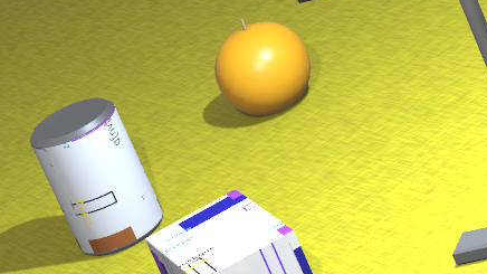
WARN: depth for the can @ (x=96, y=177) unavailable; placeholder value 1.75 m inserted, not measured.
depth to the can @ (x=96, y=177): 2.34 m
